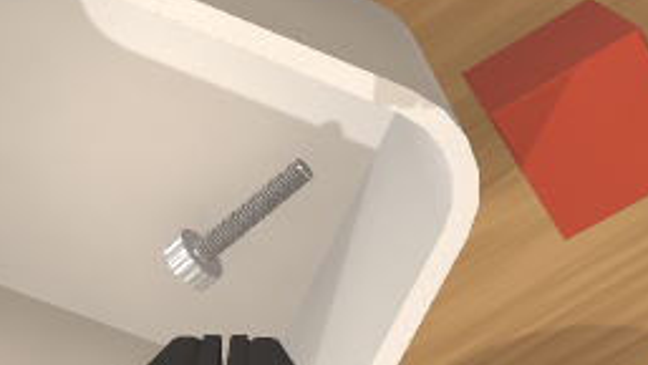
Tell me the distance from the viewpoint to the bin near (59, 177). 206 millimetres
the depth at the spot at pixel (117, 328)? 223 millimetres
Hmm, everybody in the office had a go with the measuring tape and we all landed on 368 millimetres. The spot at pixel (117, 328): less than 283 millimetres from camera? no
